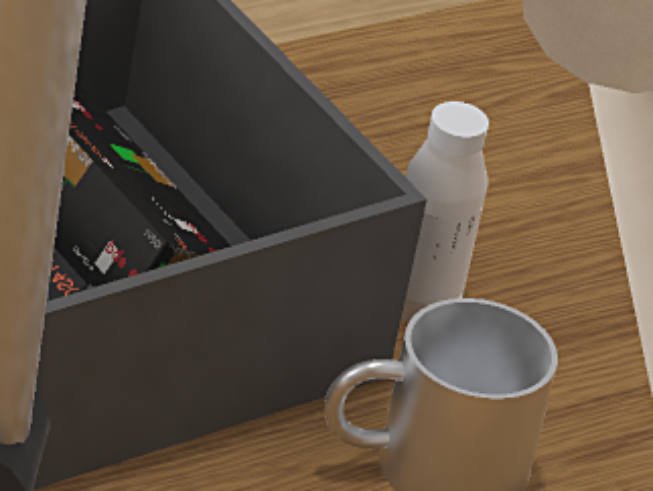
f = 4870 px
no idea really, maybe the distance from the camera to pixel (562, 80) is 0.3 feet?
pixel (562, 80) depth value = 9.2 feet.
